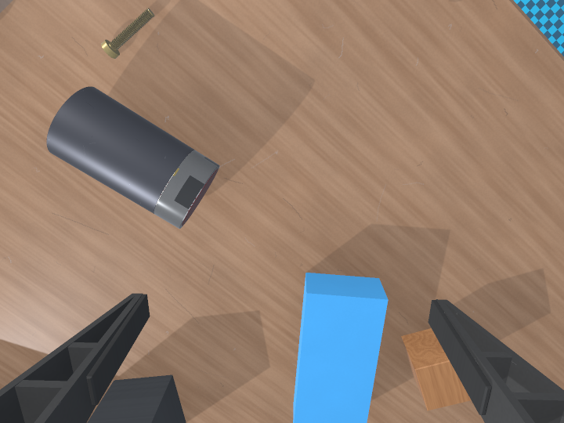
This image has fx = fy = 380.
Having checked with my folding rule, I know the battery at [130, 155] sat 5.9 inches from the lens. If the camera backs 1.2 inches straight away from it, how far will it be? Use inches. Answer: 7.1 inches
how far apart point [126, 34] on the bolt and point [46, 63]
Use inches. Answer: 1.6 inches
